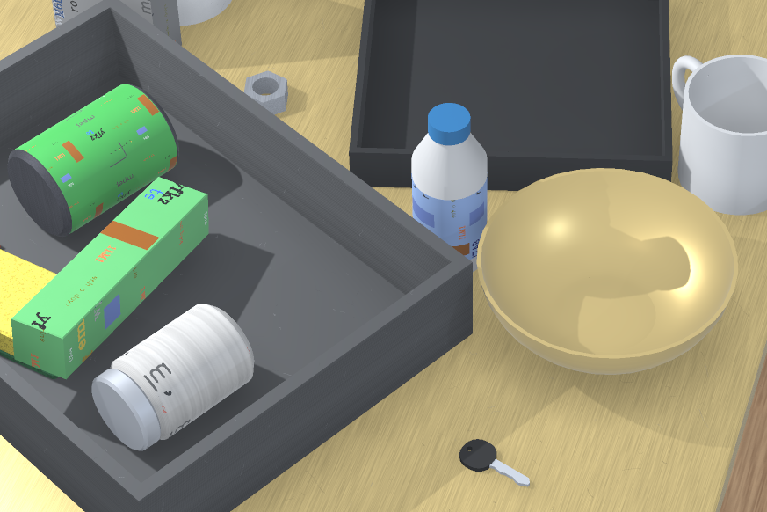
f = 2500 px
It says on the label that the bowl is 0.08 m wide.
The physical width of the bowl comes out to 0.08 m.
